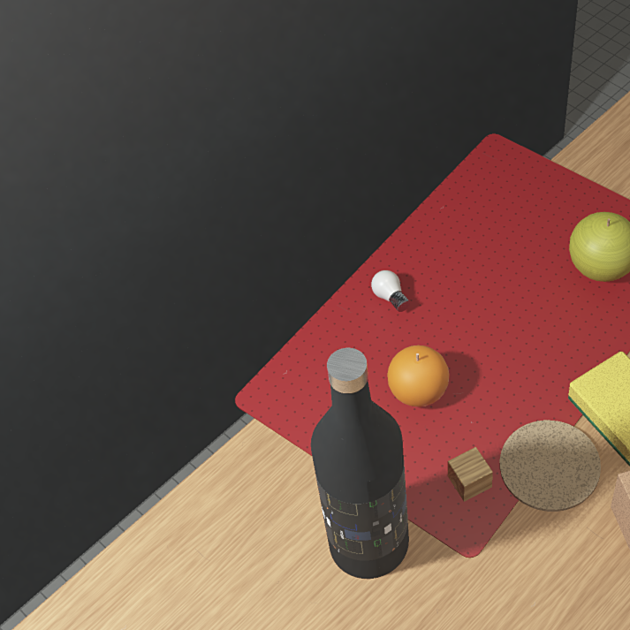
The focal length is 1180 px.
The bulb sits 1273 millimeters from the camera.
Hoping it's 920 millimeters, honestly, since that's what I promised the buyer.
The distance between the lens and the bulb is 1273 millimeters.
